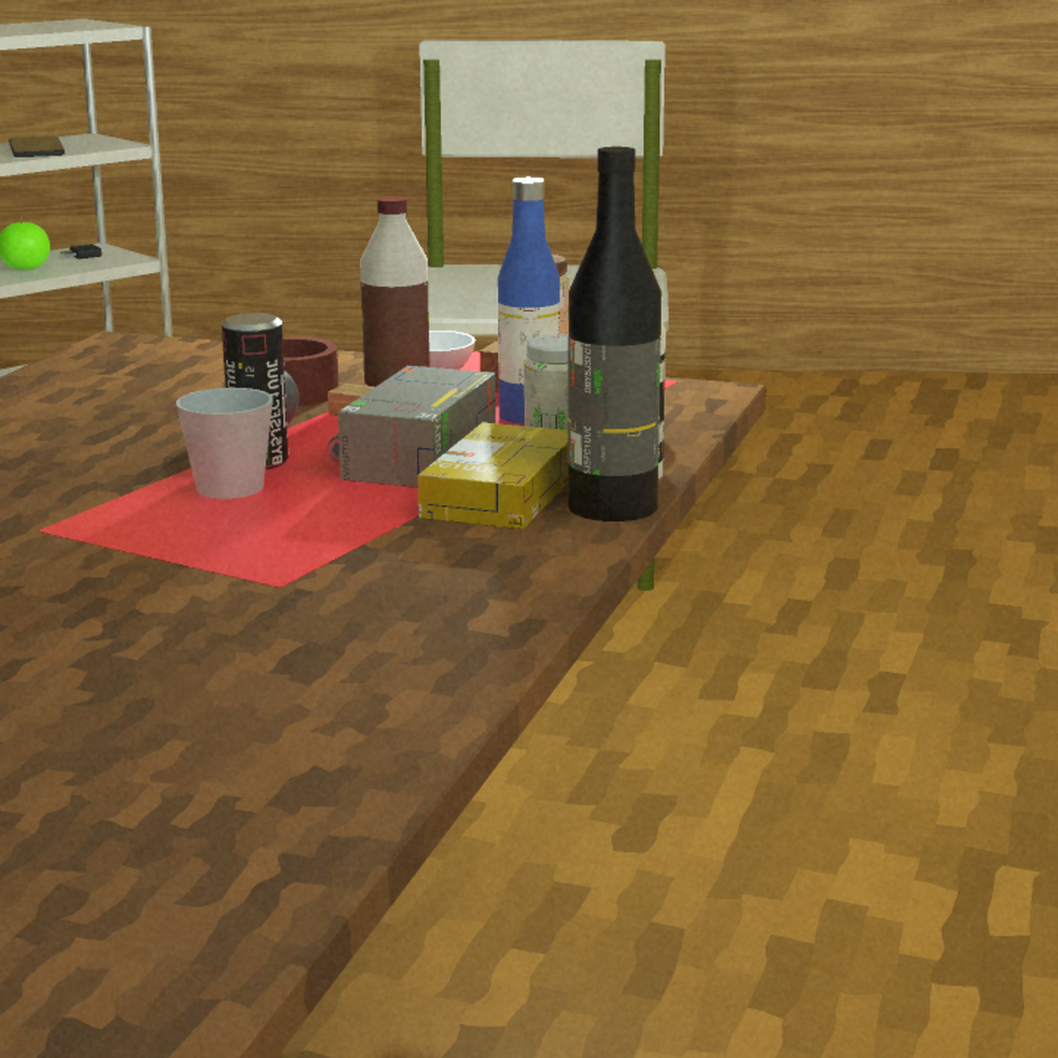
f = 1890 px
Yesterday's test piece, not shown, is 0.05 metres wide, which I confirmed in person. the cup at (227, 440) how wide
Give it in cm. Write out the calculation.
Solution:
Distance ≈ 161.6 cm
Opposite edges: (185, 443), (266, 443)
Size in the image = 266 − 185 = 81 px
Real size = distance × size in the image / focal length = 161.6 × 81 / 1890 = 6.9 cm
